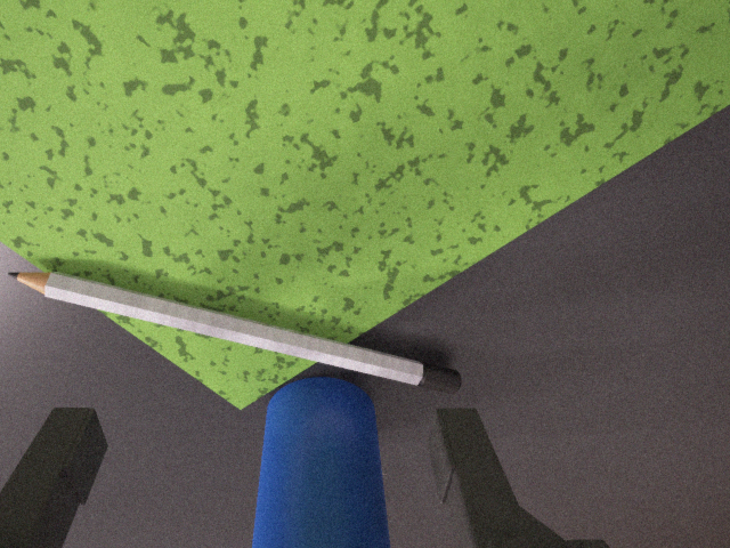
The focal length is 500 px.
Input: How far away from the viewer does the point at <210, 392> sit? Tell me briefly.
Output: Close to 15.6 centimeters.
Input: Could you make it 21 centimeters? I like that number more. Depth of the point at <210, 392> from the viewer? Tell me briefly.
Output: It's roughly 15.6 centimeters from the lens.
